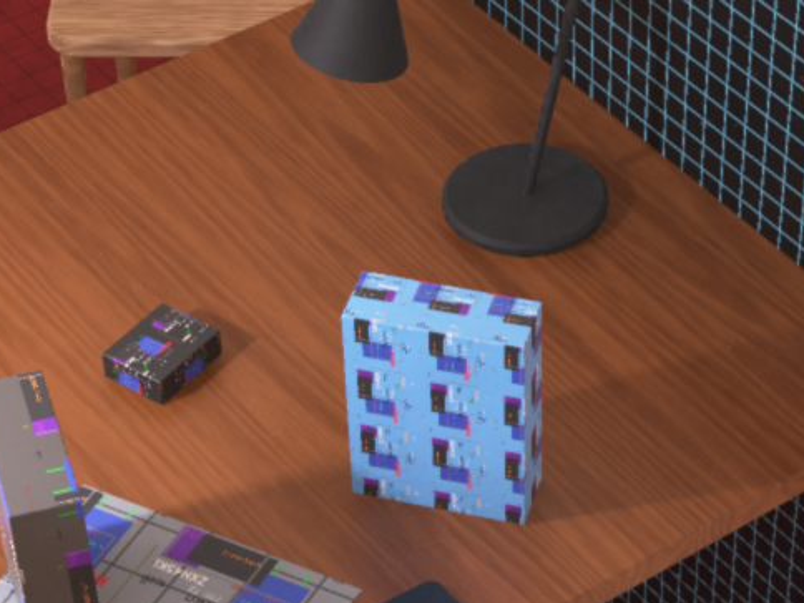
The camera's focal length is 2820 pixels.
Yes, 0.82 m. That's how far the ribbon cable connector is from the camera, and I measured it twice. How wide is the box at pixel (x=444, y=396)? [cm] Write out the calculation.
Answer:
Distance from the camera ~ 243.7 cm
Edges: (346, 380), (541, 415)
Apparent size = sqrt((541 - 346)**2 + (415 - 380)**2) = 198 px
Real size = distance from the camera * apparent size / focal length = 243.7 * 198 / 2820 = 17.1 cm
